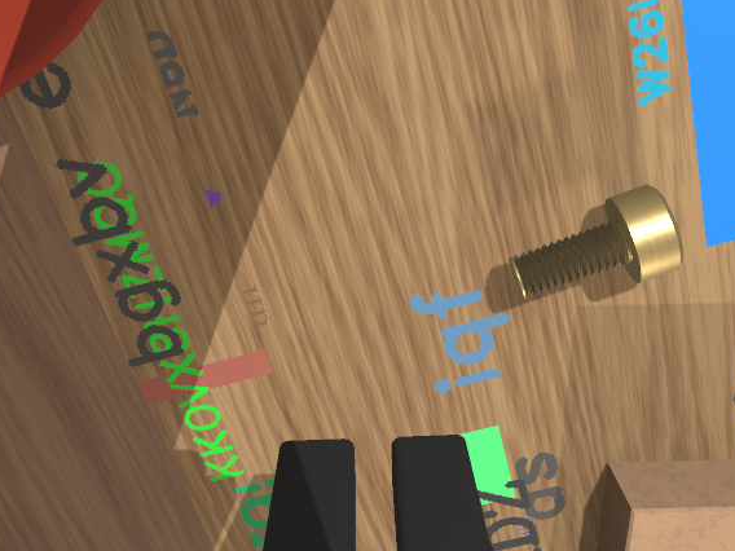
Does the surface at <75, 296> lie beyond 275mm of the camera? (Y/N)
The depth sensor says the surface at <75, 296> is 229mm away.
N

